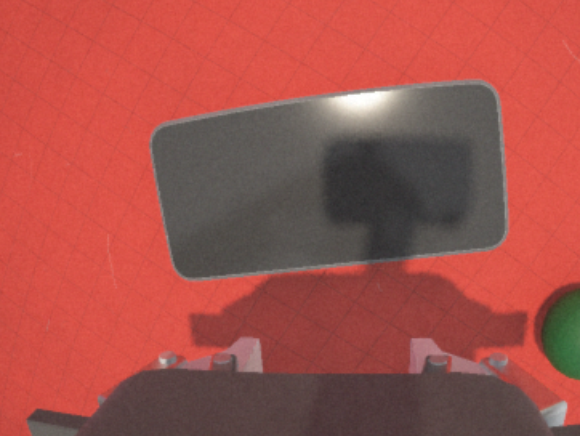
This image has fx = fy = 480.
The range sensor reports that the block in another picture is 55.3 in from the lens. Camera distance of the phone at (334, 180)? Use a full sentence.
The distance from the camera to the phone at (334, 180) is 7.2 in.
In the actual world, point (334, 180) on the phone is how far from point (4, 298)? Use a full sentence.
From point (334, 180) on the phone to point (4, 298) it is 7.7 in.
